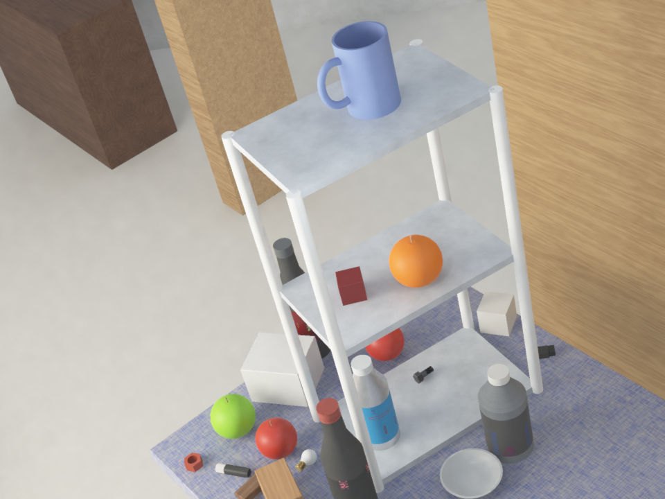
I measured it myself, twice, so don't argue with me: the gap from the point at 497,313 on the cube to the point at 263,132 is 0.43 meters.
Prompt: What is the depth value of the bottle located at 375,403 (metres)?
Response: ~1.23 meters

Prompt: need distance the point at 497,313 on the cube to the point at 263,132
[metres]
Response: 0.43 meters

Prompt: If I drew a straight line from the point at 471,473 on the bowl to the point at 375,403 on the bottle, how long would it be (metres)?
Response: ~0.13 meters

